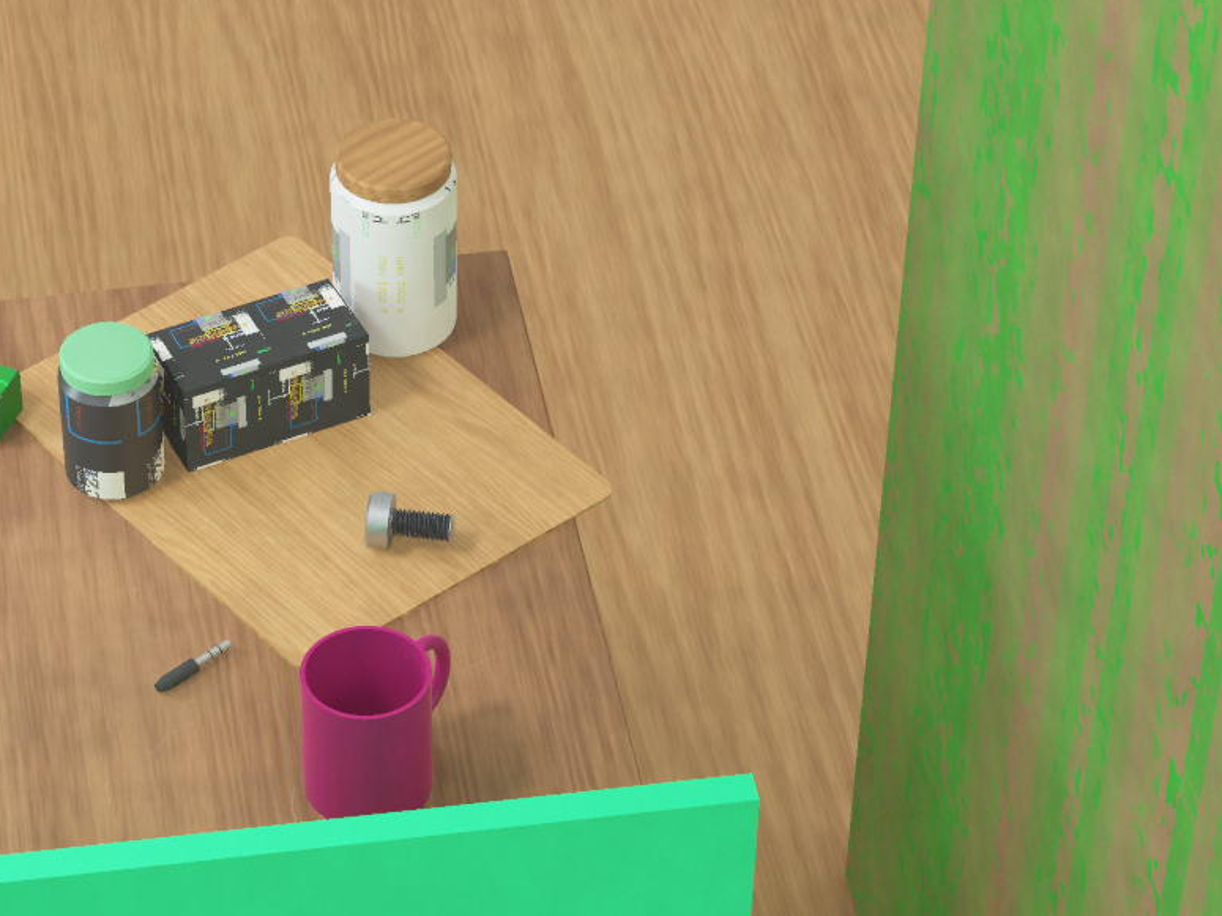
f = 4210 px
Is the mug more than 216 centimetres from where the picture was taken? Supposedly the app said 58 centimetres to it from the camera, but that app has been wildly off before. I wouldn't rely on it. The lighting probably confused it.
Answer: yes
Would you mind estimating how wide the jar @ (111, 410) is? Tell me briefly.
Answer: Approximately 7 centimetres.
